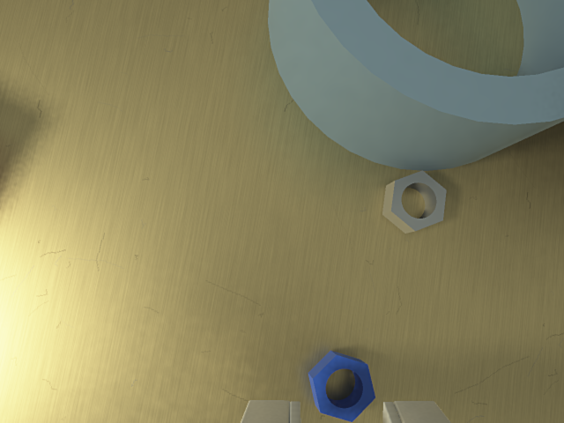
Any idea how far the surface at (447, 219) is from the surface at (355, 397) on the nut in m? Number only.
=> 0.061
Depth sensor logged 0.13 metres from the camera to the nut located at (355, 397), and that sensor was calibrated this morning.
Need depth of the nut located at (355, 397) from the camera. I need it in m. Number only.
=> 0.13
